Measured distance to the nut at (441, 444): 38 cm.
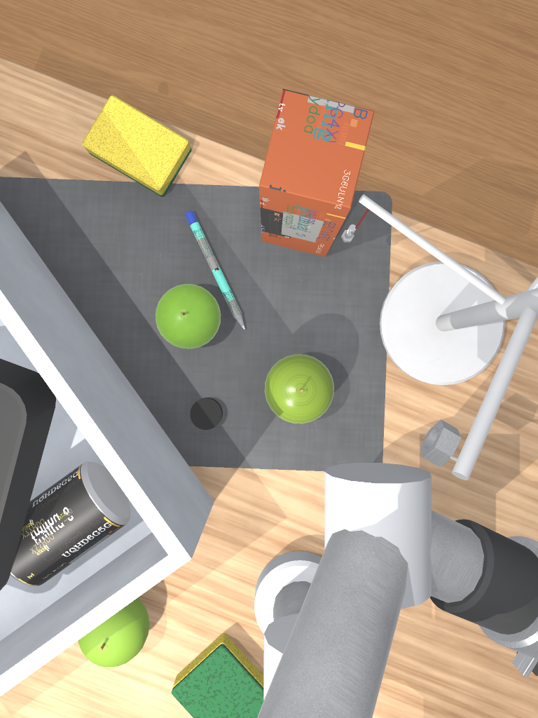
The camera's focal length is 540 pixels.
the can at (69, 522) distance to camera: 53.4 cm
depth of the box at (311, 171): 42.3 cm
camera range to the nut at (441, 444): 38 cm
